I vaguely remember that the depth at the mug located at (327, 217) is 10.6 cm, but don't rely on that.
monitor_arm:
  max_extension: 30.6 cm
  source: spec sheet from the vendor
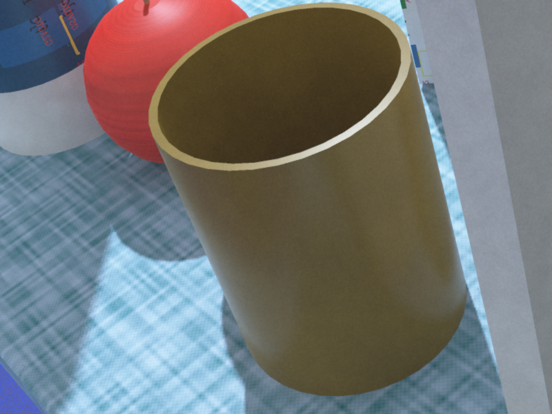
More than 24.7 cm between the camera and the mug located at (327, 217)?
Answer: yep
